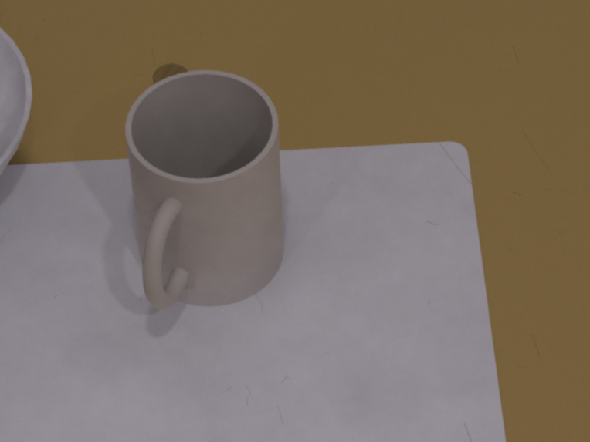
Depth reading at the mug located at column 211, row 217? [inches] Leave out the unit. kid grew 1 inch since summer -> 45.1
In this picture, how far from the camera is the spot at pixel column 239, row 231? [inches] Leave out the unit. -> 45.7
